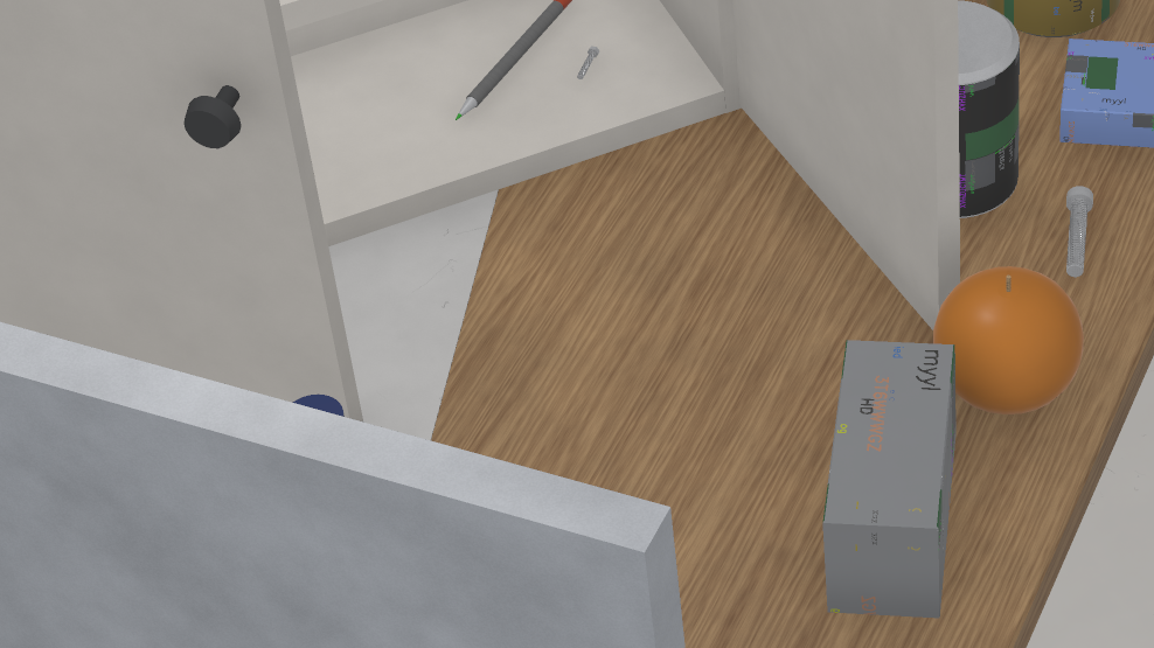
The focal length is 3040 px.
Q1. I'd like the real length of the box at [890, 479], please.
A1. Looks like 0.14 m.

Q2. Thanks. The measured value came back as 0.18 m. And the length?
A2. It's 0.18 m long.

